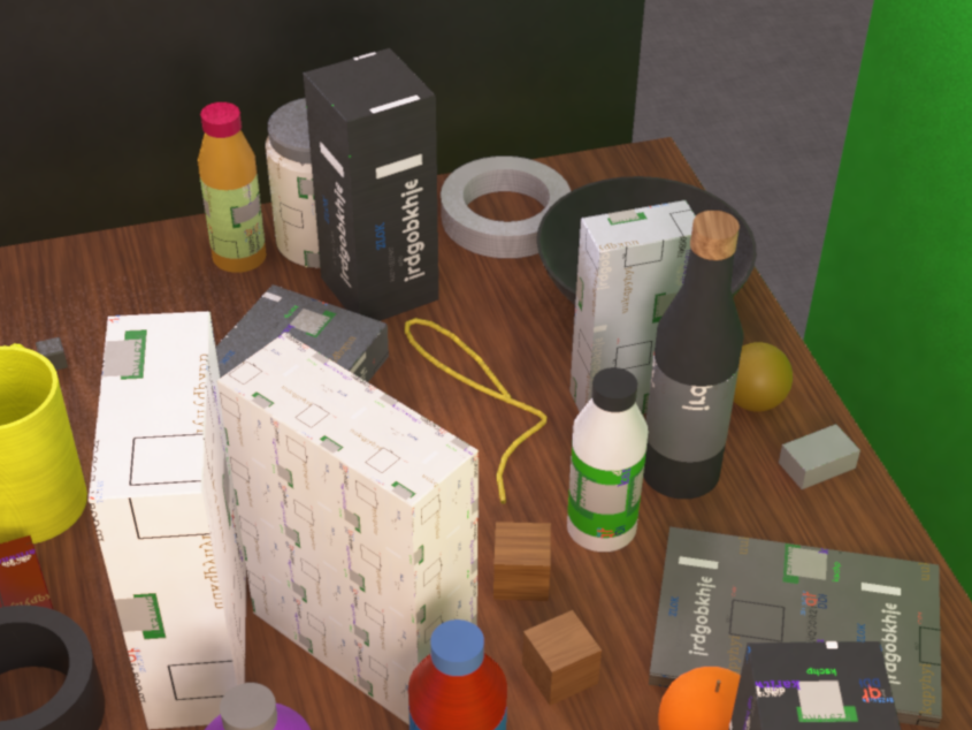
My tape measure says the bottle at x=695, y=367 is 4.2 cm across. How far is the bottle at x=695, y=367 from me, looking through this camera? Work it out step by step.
True span ≈ 4.2 cm, as given
Opposite edges: (655, 347), (739, 361)
Apparent span = √((739 - 655)² + (361 - 347)²) = 85 px
Focal length ≈ 1570 px
Depth = focal length × true span / apparent span = 1570 × 4.2 / 85 = 77.6 cm
